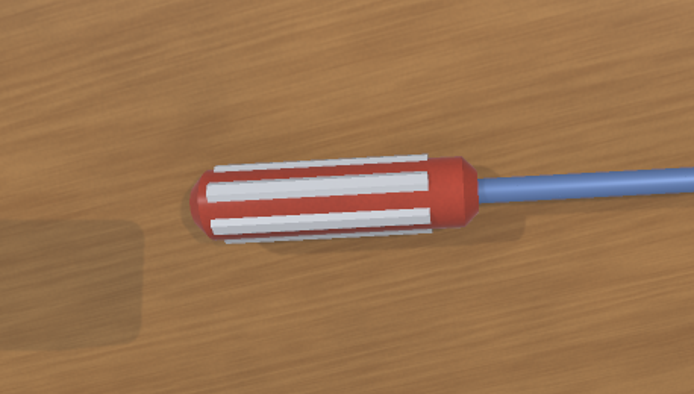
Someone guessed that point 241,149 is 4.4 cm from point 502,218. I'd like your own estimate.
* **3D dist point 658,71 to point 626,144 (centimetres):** 1.6
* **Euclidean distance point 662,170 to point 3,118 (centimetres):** 14
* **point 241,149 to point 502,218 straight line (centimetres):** 6
